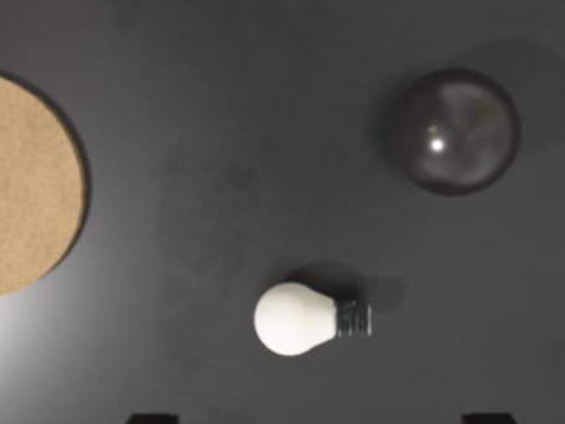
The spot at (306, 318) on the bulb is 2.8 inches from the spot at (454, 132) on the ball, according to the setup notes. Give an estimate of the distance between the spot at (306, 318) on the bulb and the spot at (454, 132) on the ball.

2.8 inches

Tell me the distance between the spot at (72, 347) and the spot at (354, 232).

4.1 inches

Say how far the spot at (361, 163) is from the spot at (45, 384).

5.2 inches

